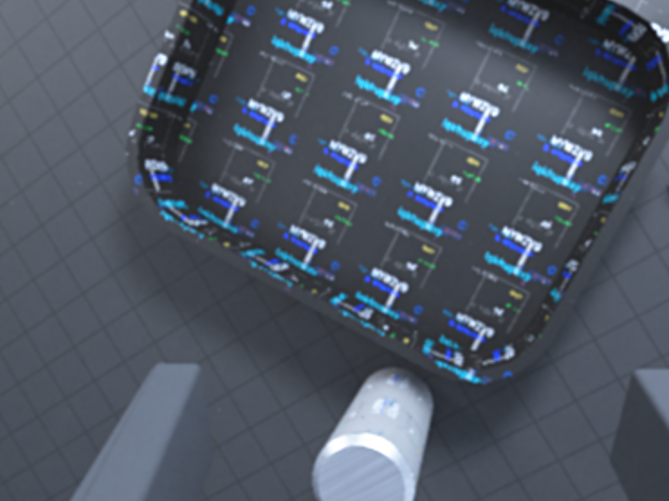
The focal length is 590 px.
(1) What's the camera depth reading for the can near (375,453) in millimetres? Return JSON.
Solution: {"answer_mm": 291}
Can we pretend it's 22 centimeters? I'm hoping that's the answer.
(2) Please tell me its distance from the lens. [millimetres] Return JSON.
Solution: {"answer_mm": 291}
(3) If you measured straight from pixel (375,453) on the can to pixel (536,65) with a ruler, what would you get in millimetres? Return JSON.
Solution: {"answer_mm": 265}
